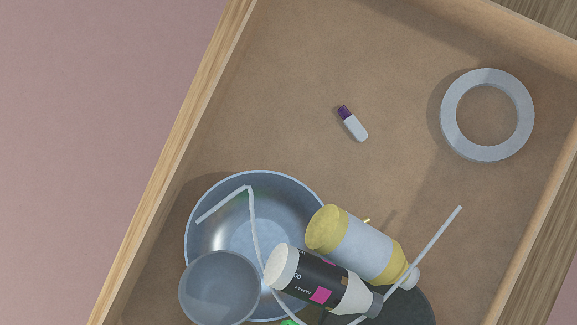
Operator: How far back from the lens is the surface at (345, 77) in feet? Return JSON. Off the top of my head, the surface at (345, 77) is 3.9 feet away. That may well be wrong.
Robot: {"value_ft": 10.7}
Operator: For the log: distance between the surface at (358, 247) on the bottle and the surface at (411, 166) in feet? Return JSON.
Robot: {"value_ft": 0.6}
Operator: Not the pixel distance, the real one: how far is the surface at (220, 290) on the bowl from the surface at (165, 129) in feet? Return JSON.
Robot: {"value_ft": 3.1}
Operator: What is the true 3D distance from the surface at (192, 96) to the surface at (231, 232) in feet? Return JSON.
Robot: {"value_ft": 0.6}
